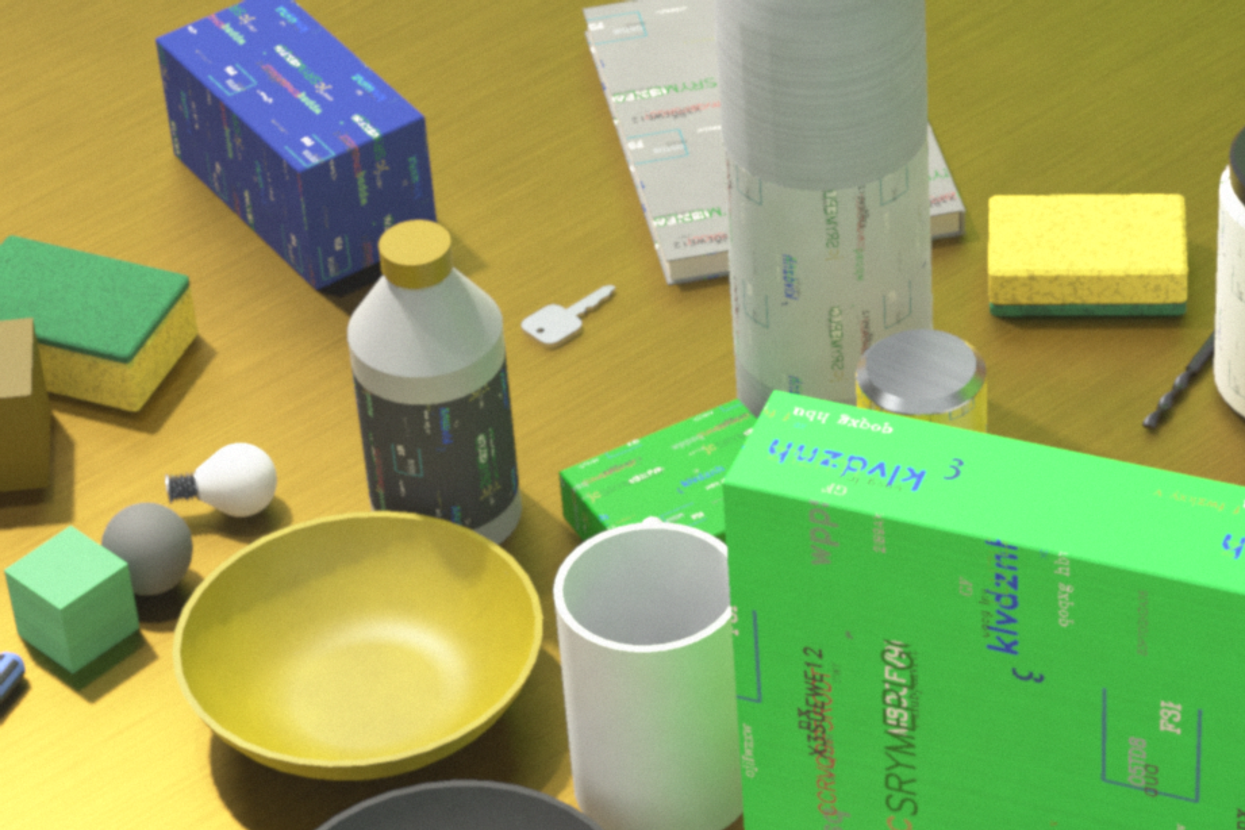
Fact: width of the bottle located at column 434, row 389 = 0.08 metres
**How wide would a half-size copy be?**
0.04 metres.

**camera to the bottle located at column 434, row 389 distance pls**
~2.32 metres.

